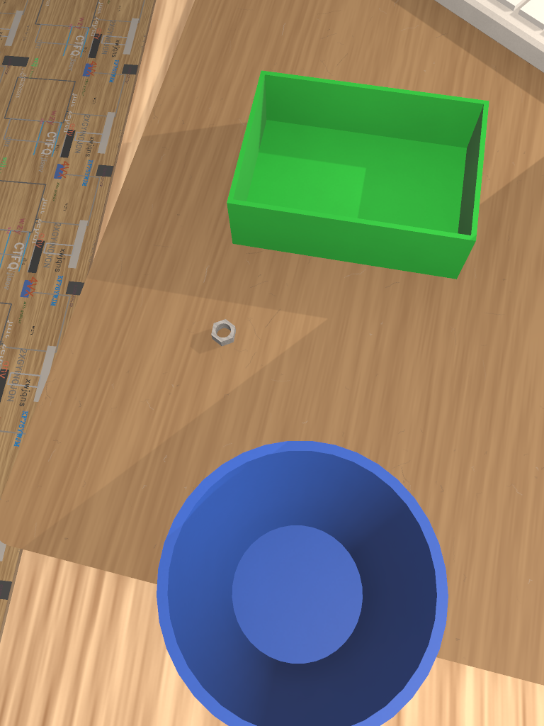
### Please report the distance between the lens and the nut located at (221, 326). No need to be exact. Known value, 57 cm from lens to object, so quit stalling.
57 cm.

